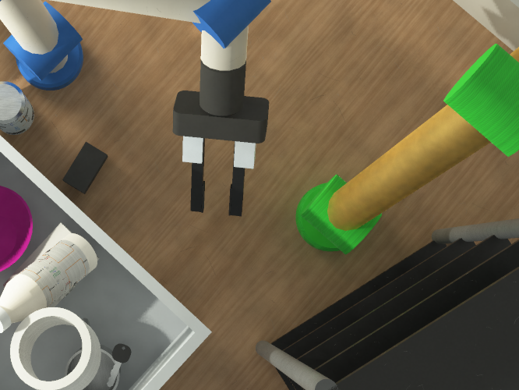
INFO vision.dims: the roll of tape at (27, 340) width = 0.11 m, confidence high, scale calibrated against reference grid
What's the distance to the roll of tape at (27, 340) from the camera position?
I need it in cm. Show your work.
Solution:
Physical span ≈ 11.0 cm (from the question)
Opposite edges: (16, 328), (94, 375)
Span in the image = √((94 - 16)² + (375 - 328)²) = 91 px
Focal length ≈ 1270 px
Distance from the camera = focal length × physical span / span in the image = 1270 × 11.0 / 91 = 153.5 cm
